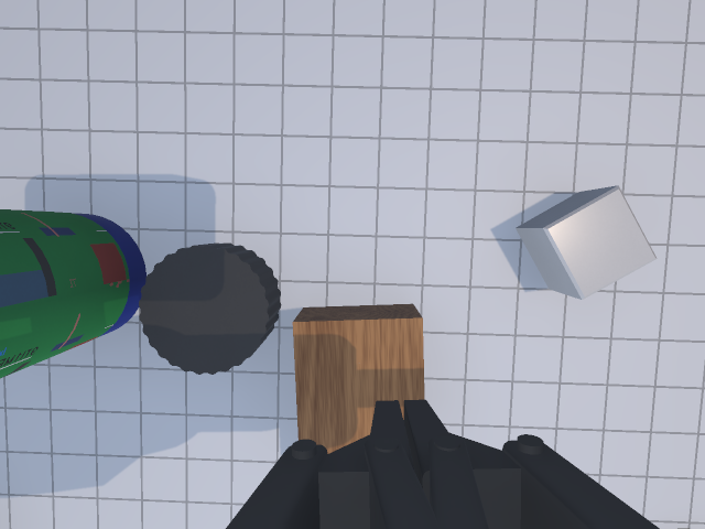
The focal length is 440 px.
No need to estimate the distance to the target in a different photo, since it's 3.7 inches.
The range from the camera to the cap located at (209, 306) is 6.8 inches.
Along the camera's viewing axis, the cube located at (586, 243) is 6.5 inches out.
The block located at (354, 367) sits 6.7 inches from the camera.
